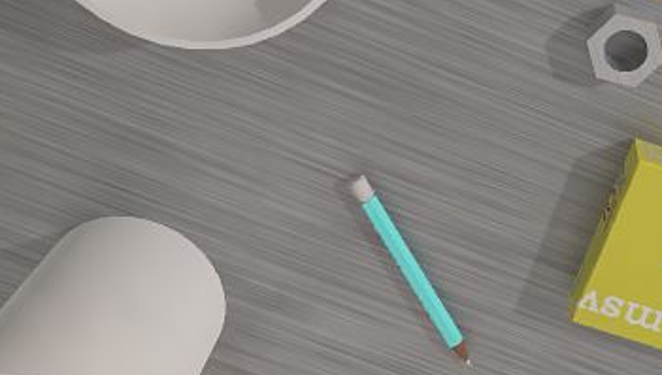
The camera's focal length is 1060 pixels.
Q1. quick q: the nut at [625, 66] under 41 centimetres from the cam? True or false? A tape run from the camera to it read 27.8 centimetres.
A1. True

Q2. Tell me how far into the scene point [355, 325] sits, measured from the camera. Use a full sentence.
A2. Point [355, 325] has a depth from the camera of 34 centimetres.

